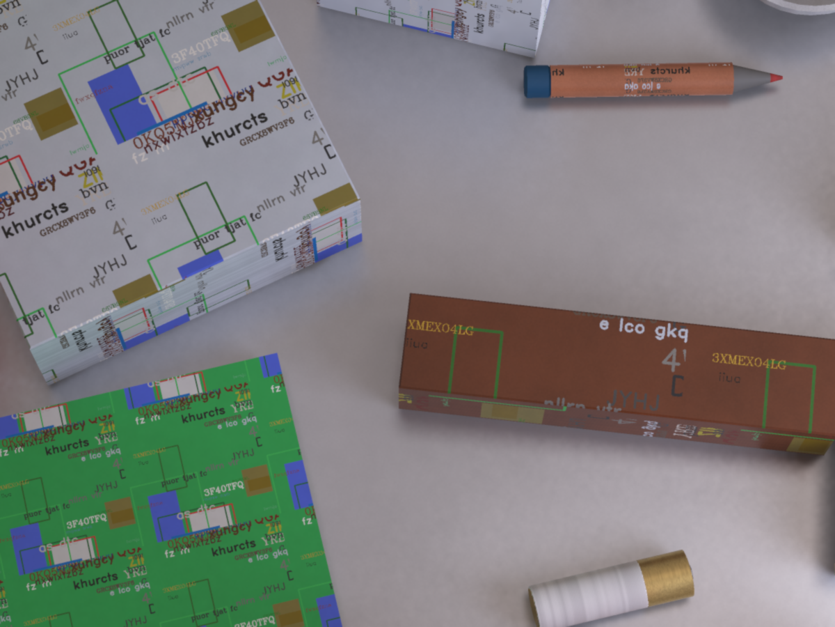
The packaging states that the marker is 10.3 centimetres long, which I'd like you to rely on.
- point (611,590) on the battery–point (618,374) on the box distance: 8 centimetres
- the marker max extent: 10.3 centimetres
